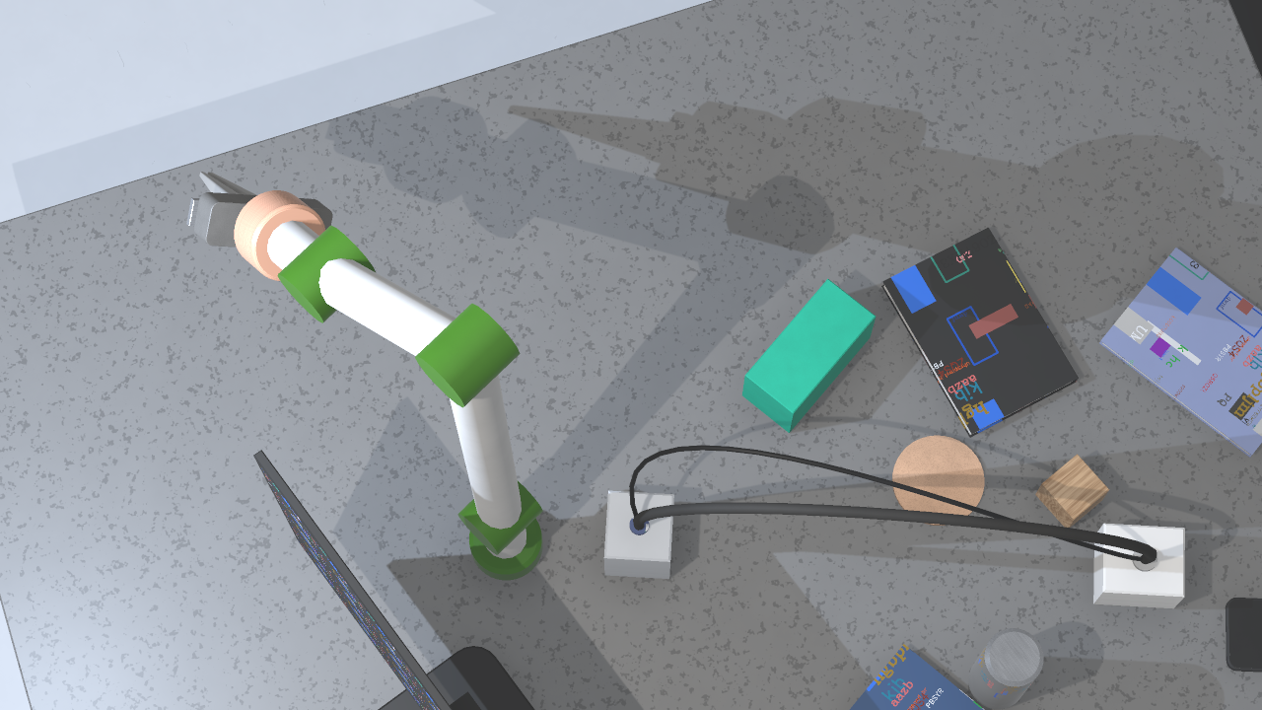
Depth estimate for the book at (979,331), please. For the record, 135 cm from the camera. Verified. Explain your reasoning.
Depth = 135.0 cm, as given
There's nothing to calculate: the depth is 135.0 cm.
